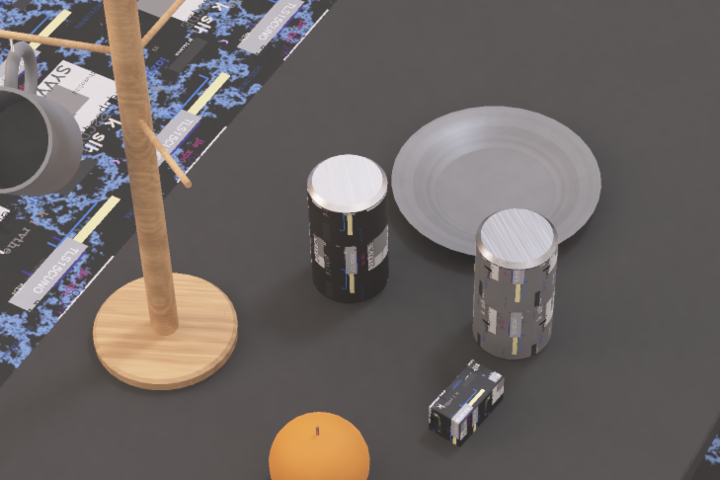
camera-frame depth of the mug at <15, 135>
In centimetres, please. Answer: Roughly 164 cm.
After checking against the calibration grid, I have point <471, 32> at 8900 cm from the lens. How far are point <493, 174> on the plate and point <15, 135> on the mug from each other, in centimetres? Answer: Roughly 47 cm.
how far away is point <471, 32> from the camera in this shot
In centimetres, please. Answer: I think there's been a mix-up: it looks like 204 cm, not 8900 cm.
